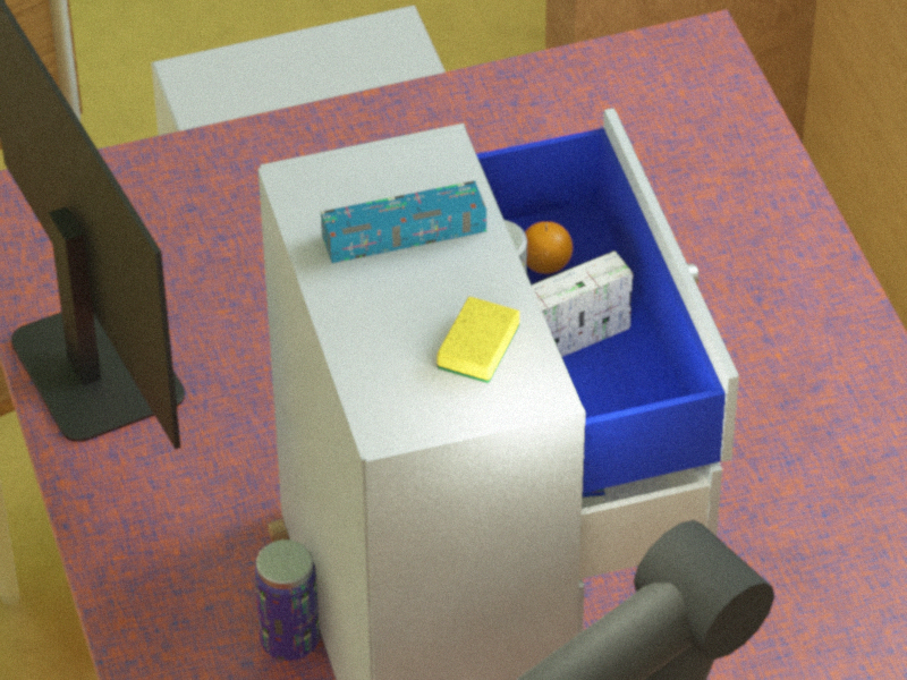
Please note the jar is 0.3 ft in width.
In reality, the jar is 0.3 ft wide.
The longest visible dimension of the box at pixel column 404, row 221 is 0.8 ft.
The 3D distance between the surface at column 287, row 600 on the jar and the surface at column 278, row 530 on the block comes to 0.9 ft.
